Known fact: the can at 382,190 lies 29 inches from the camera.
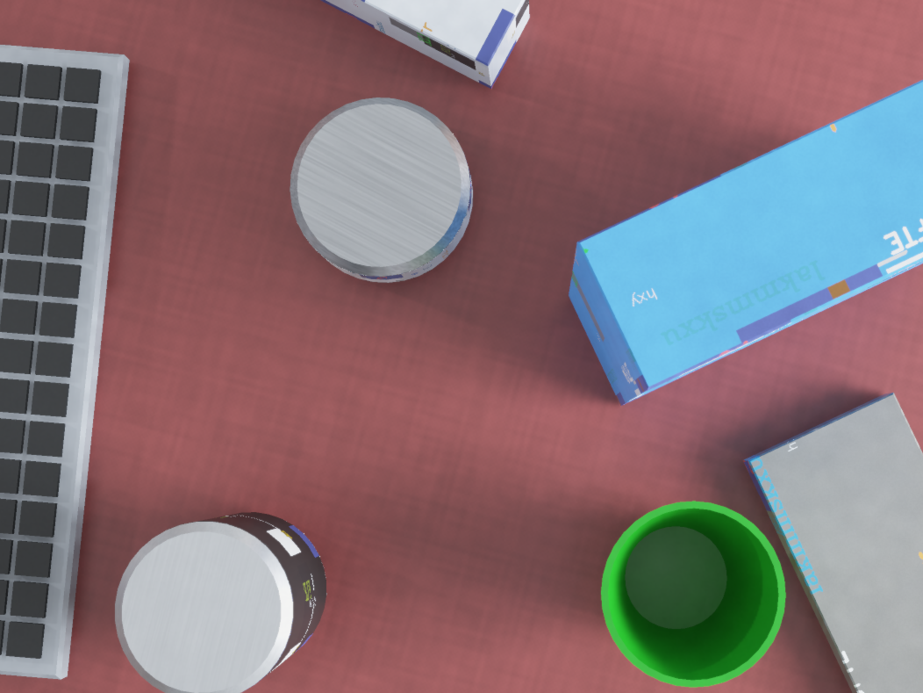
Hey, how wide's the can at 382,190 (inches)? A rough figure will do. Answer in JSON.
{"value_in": 3}
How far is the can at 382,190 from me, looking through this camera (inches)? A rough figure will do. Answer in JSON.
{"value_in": 29}
